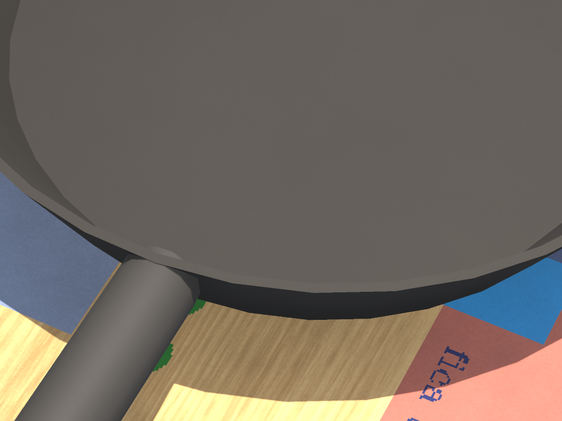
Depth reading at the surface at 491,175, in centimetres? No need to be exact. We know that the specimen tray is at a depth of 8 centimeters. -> 68
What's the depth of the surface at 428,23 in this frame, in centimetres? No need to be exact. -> 72
